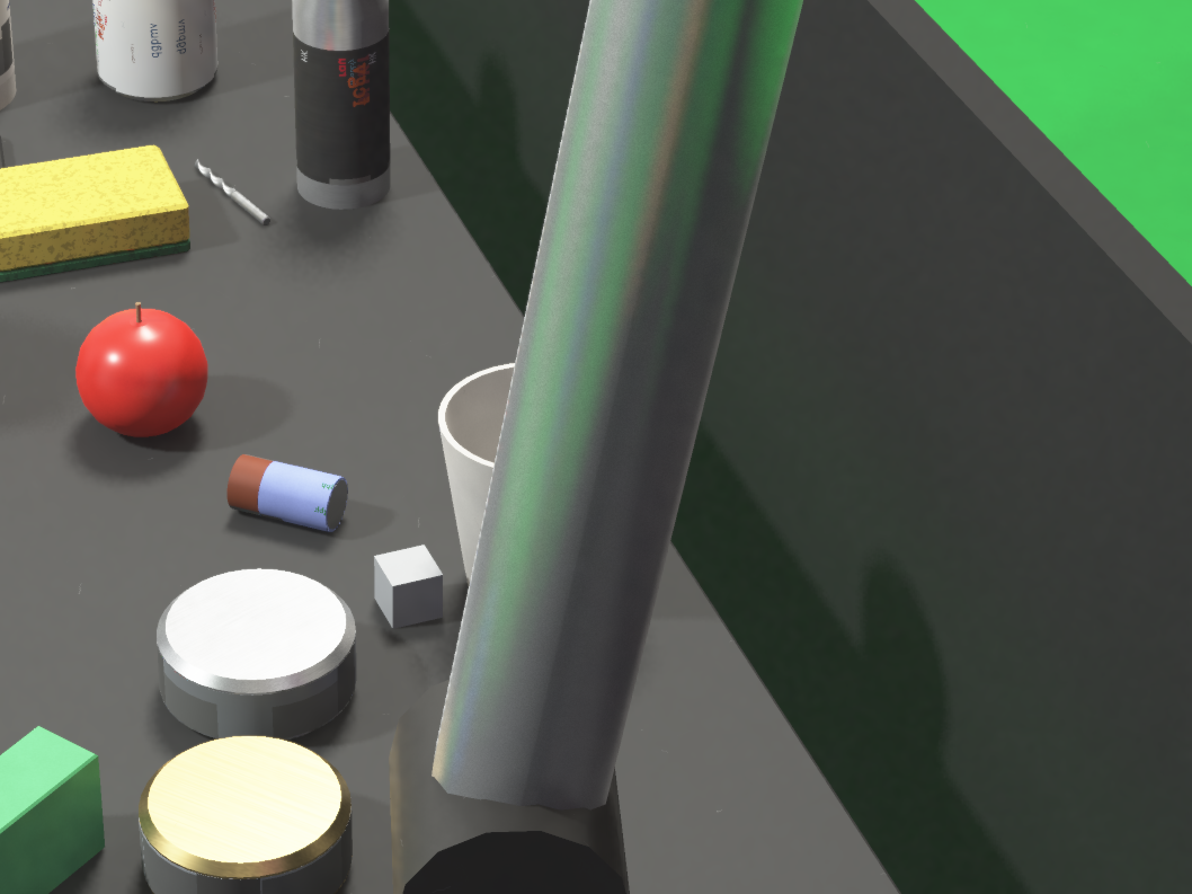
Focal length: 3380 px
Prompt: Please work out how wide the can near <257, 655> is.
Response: About 0.08 m.

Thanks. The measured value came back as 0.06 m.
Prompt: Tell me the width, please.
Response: 0.06 m.

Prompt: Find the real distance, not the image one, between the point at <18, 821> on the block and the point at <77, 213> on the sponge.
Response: About 0.36 m.

